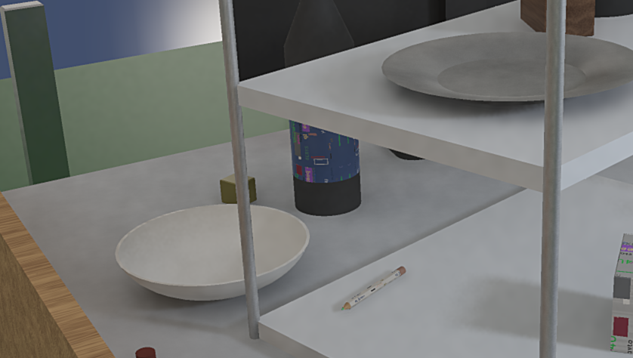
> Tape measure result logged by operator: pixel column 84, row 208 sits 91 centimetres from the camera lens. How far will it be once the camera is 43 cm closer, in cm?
It works out to 48 cm.
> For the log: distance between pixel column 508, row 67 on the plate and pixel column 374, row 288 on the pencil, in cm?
Straight line: 18.1 cm.
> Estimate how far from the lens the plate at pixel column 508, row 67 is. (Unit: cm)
61.3 cm from the camera.
